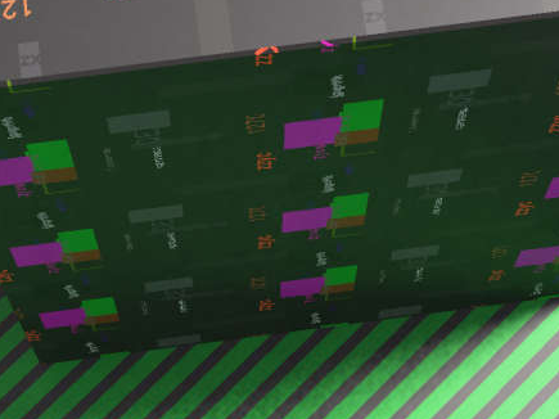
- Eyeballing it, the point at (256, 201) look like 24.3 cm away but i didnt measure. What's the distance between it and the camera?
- 45 cm
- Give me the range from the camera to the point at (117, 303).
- 52 cm
